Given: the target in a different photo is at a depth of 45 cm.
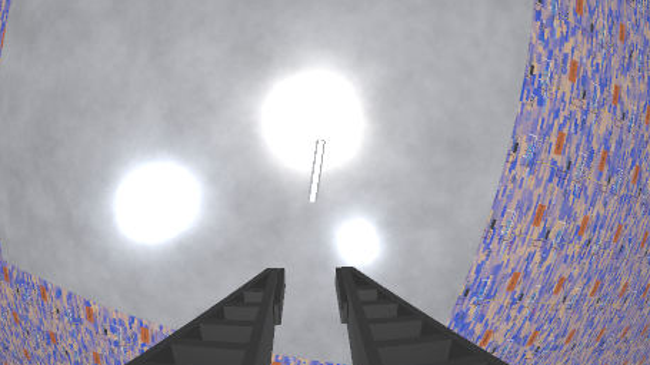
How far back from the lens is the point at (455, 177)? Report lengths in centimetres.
36.2
